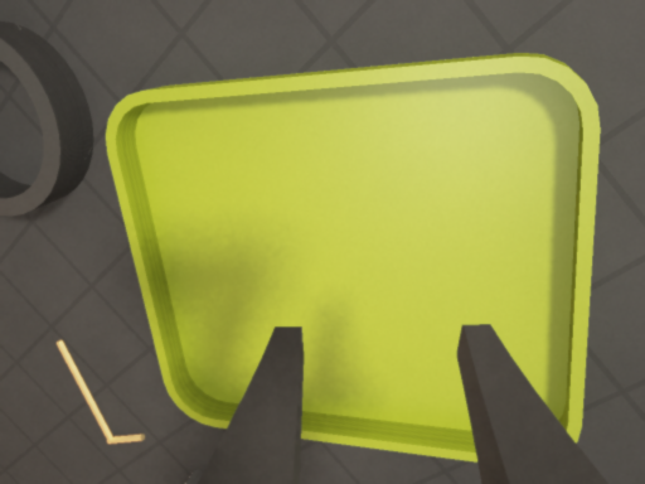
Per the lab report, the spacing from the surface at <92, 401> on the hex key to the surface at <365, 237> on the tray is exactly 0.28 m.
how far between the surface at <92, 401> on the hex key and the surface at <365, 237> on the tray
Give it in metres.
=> 0.28
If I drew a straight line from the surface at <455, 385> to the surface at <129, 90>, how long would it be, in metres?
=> 0.268
